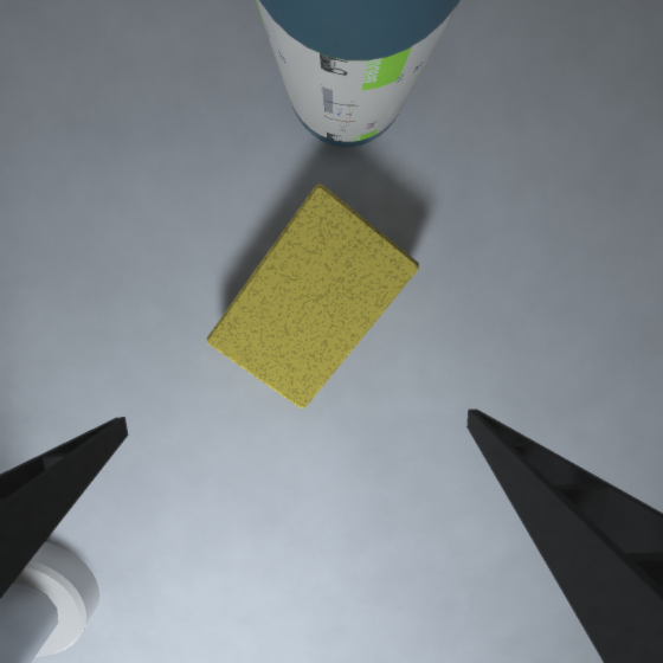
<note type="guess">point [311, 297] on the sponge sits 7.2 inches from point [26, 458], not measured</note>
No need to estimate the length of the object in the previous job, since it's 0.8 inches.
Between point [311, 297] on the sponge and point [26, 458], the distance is 9.4 inches.
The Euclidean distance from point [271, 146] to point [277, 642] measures 14.5 inches.
